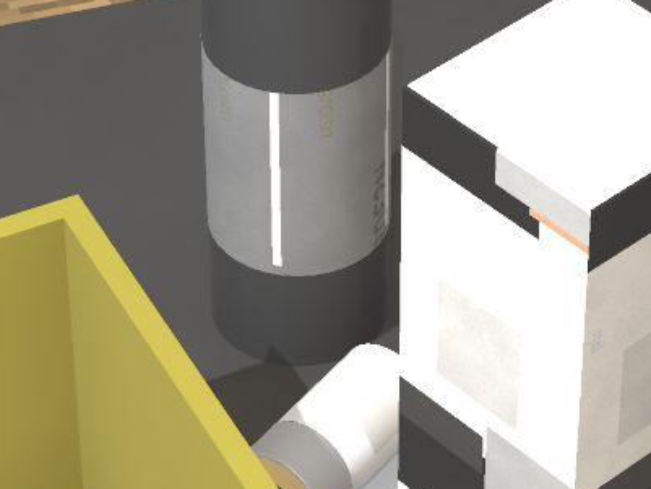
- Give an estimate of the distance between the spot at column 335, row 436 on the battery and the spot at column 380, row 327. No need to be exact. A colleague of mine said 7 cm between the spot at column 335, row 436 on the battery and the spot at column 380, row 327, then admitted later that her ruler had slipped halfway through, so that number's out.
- 9 cm.
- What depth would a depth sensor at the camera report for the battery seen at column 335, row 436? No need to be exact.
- 108 cm.
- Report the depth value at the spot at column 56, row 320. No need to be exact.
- 105 cm.
